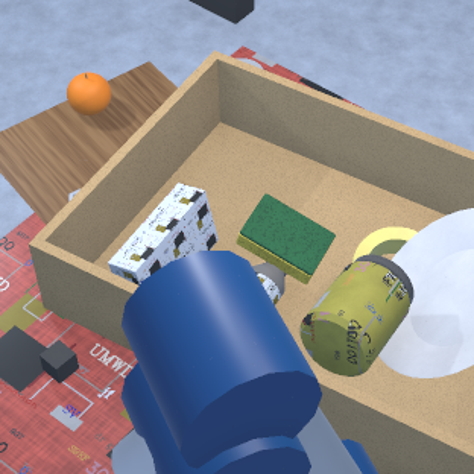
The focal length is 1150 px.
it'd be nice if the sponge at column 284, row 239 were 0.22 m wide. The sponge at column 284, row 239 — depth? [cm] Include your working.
Real size ≈ 10.2 cm
Edge pixels: (250, 217), (321, 260)
Size in pixels = sqrt((321 - 250)^2 + (260 - 217)^2) = 83 px
Distance = focal length * real size / size in pixels = 1150 * 10.2 / 83 = 141.3 cm
